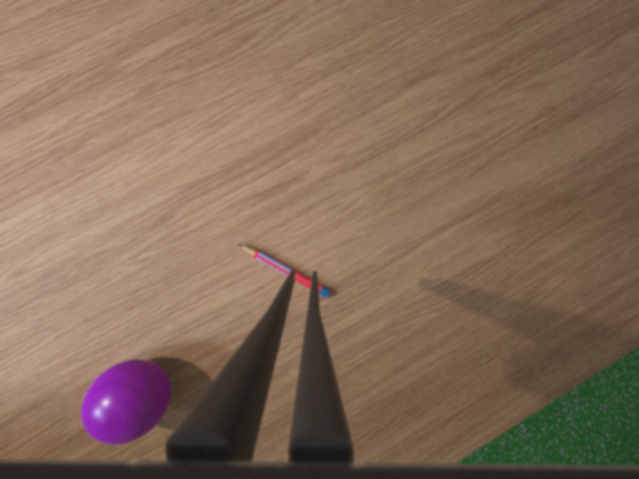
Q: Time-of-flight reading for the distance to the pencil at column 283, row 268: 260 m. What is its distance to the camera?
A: It looks closer to 255 mm, so I'd double-check that 260 m.
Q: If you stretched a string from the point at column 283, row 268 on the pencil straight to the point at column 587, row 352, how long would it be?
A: 314 mm
